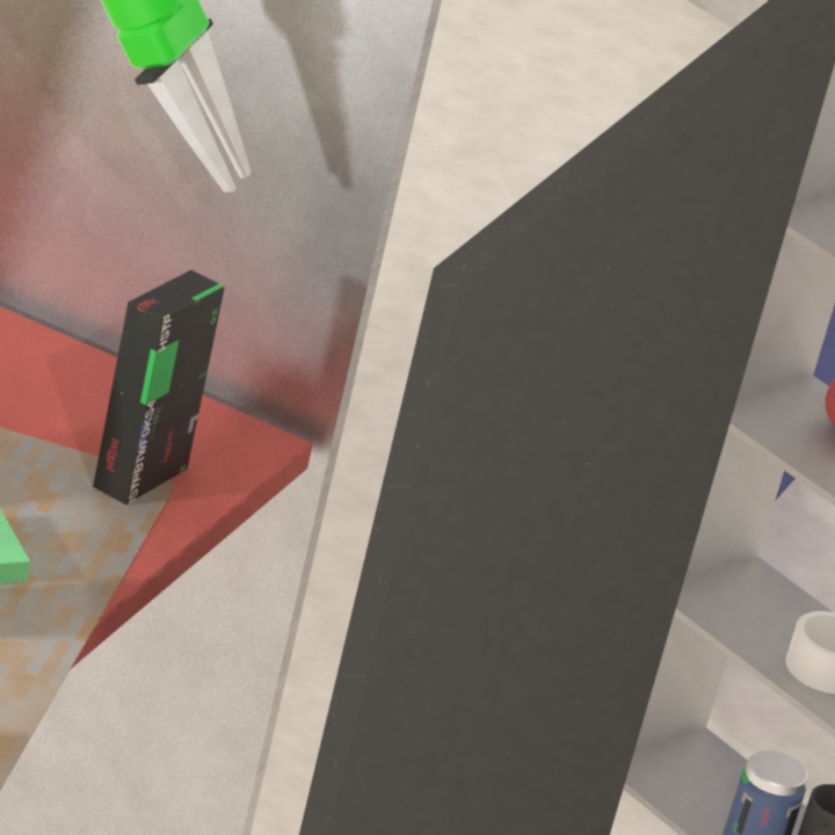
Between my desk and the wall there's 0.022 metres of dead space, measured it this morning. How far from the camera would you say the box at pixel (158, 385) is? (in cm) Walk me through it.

Real size ~ 19.1 cm
Opposite edges: (134, 498), (180, 275)
Size in pixels = sqrt((180 - 134)**2 + (498 - 275)**2) = 228 px
Focal length ~ 3680 px
Depth = focal length * real size / size in pixels = 3680 * 19.1 / 228 = 308.3 cm
